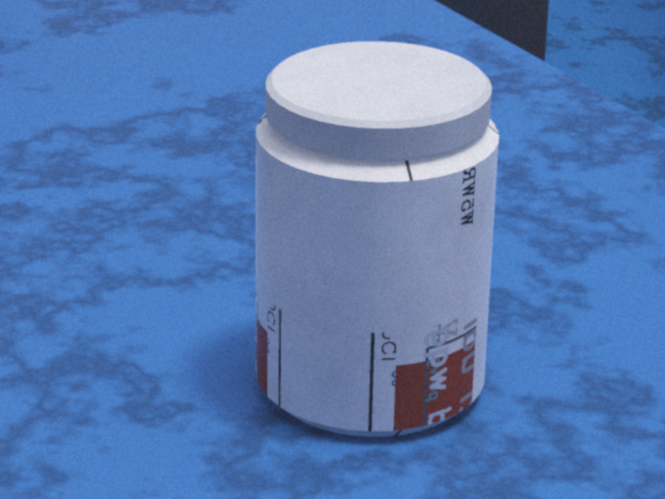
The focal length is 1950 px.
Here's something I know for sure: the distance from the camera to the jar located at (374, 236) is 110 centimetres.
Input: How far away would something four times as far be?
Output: 440 centimetres.
